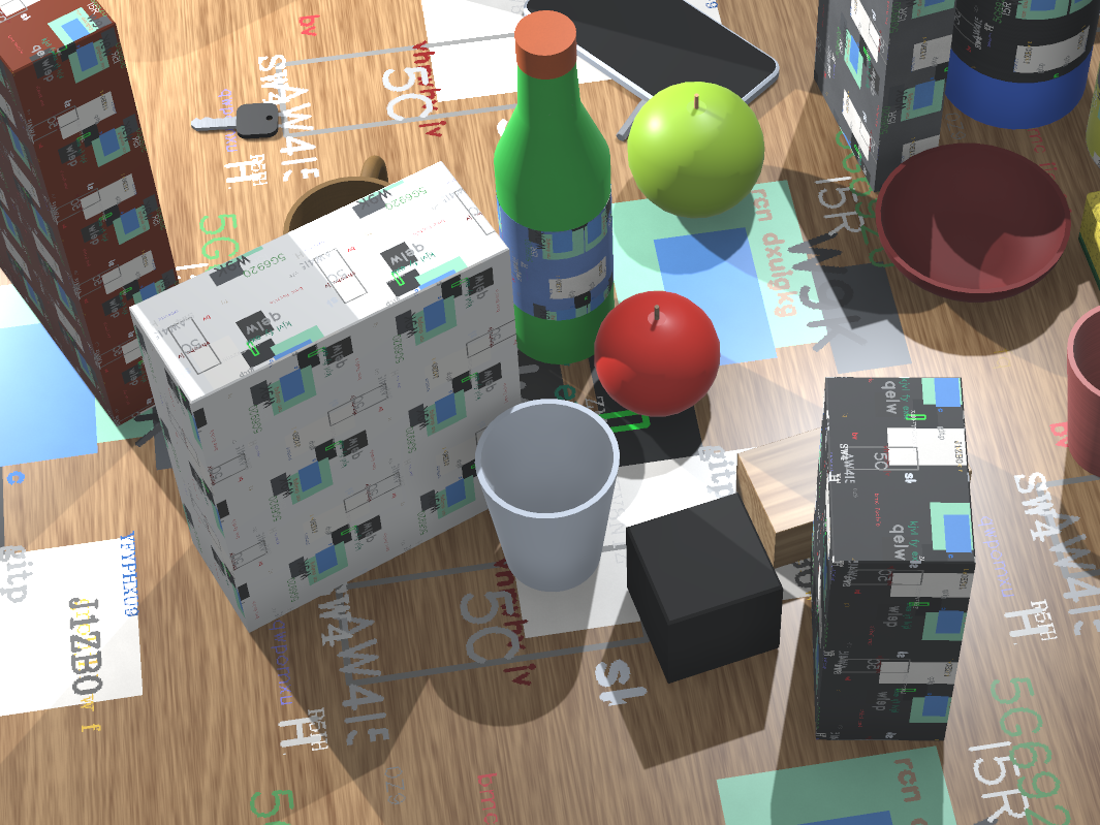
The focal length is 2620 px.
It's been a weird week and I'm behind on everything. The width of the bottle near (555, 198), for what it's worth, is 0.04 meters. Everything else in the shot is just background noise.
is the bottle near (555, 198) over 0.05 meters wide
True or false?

false

